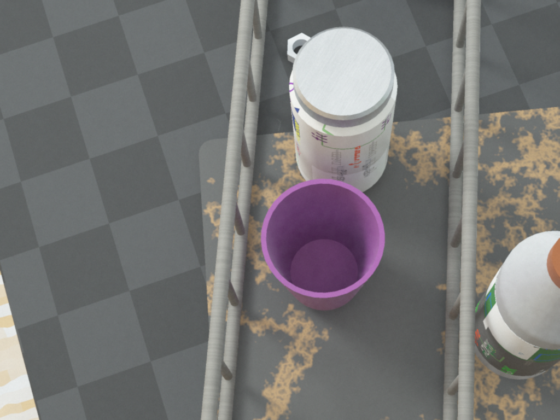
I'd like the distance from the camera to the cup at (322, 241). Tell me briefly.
Roughly 68.4 centimeters.
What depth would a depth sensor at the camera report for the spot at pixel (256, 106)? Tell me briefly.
71.1 centimeters, roughly.
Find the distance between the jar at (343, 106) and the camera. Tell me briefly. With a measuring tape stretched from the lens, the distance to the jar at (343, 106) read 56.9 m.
About 56.9 centimeters, going by the photo. Is 56.9 m a typo?
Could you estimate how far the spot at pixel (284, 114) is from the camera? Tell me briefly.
I'd estimate 72 centimeters.
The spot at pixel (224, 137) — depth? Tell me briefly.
Maybe 71.7 centimeters.
